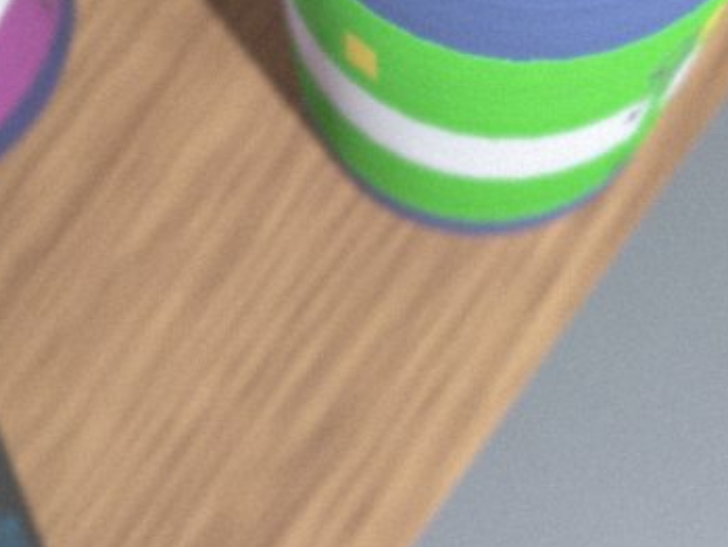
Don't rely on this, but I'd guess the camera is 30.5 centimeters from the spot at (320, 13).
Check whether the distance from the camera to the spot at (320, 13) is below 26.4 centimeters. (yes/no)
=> yes
